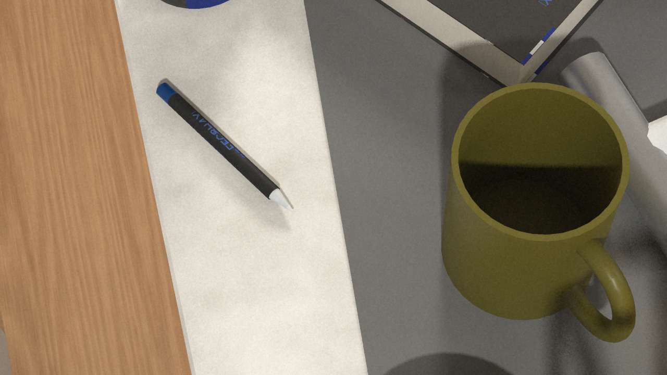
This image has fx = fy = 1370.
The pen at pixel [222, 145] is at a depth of 68.6 cm.
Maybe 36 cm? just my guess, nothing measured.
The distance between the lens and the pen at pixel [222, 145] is 68.6 cm.
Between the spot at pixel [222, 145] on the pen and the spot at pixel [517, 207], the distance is 15 cm.
